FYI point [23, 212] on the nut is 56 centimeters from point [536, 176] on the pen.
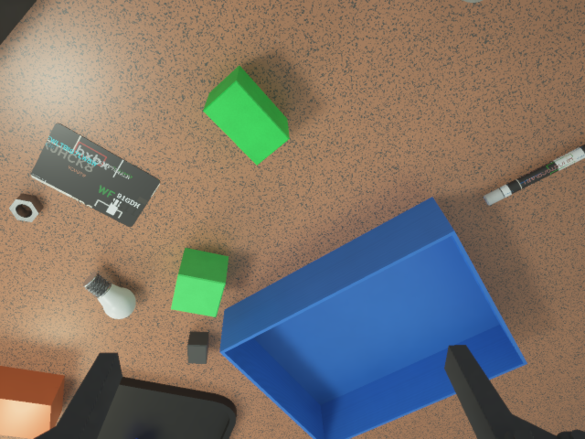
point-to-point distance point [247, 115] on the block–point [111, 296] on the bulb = 28.4 centimeters
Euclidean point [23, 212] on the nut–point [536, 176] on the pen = 56 centimeters
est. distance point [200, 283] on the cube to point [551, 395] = 58.9 centimeters
